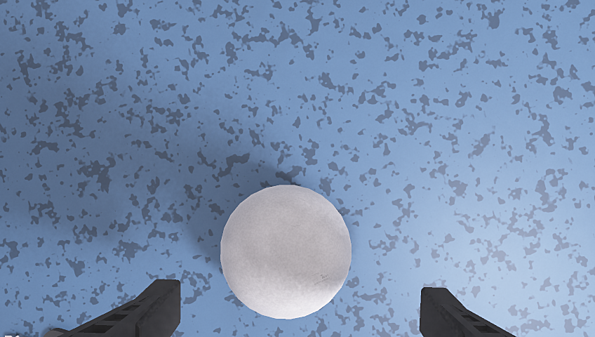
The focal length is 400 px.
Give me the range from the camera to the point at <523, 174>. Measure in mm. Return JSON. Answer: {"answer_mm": 200}
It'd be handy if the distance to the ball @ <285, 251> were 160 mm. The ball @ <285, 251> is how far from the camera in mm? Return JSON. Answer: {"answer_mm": 149}
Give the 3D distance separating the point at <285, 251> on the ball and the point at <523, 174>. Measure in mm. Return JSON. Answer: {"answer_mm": 130}
